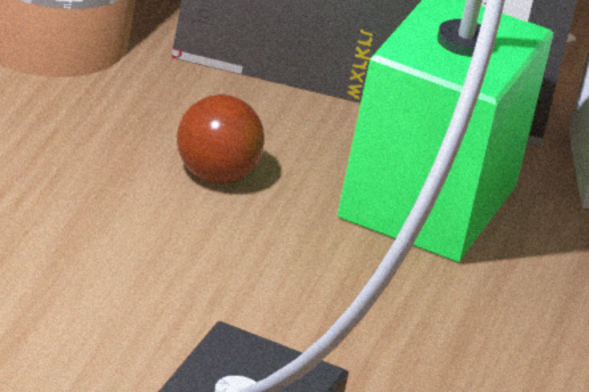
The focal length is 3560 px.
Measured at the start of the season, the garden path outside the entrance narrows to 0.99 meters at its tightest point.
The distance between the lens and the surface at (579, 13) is 1.94 meters.
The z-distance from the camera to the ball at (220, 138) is 1.7 meters.
